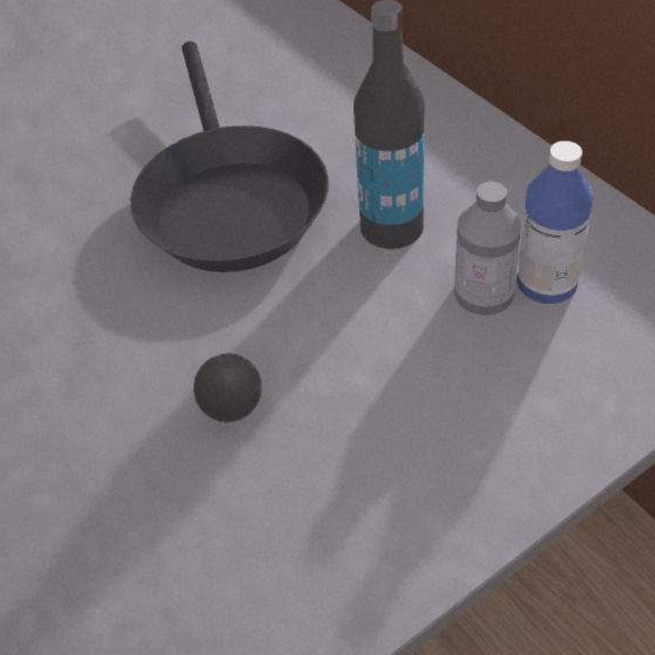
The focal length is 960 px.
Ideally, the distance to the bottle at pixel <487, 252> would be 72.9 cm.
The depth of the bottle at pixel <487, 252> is 97.4 cm.
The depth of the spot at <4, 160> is 127.4 cm.
